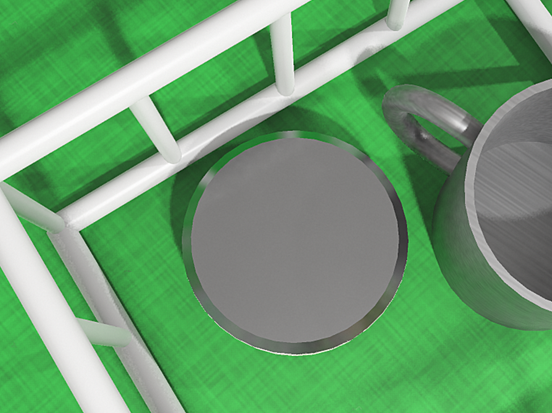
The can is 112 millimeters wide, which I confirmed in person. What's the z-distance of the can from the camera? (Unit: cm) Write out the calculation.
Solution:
Physical span ≈ 11.2 cm (given)
Opposite edges: (215, 321), (374, 162)
Span in pixels = √((374 - 215)² + (321 - 162)²) = 225 px
Focal length ≈ 840 px
Distance from the camera = focal length · physical span / span in pixels = 840 · 11.2 / 225 = 41.8 cm
